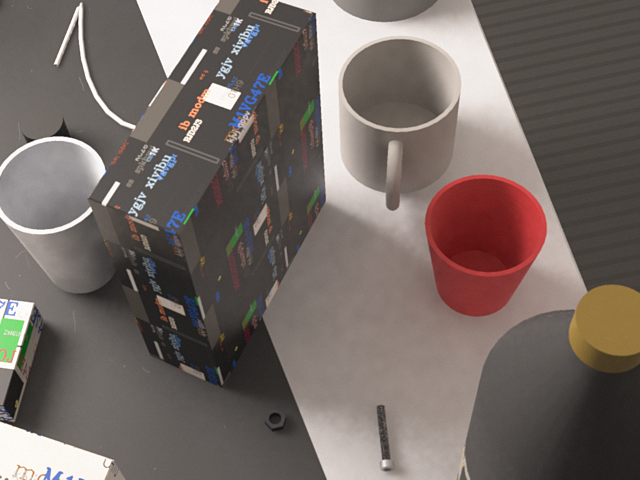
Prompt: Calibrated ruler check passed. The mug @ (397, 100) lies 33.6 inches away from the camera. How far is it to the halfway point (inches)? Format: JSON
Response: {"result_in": 16.8}

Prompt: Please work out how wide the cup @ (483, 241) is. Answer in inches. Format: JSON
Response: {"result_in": 3}

